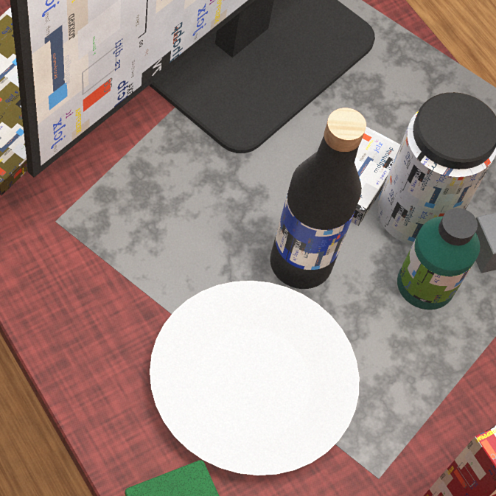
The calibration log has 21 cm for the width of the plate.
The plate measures 21 cm across.
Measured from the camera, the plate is 121 cm away.
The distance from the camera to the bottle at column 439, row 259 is 116.4 cm.
